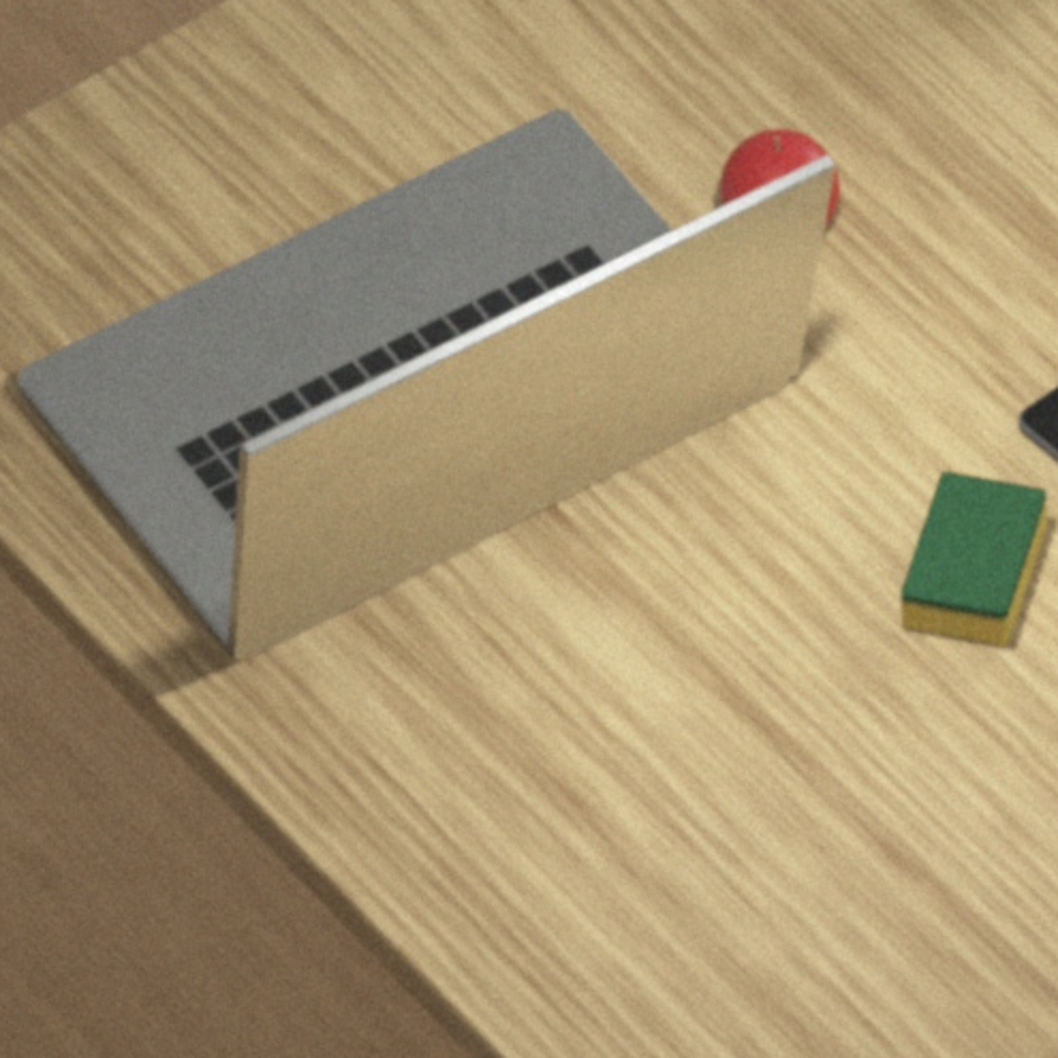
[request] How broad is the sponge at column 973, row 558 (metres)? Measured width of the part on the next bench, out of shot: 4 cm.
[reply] About 0.06 m across.
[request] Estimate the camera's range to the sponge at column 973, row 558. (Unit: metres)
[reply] I'd estimate 4.44 m.
